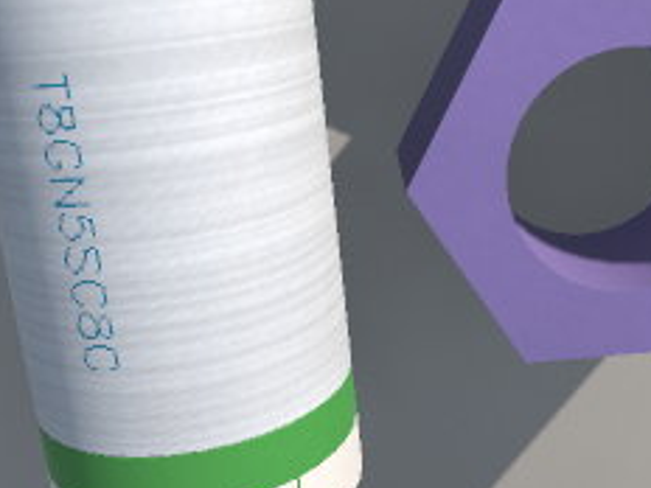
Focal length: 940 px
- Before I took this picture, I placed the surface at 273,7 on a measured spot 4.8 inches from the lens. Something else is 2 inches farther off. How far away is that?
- That comes to 6.8 inches.
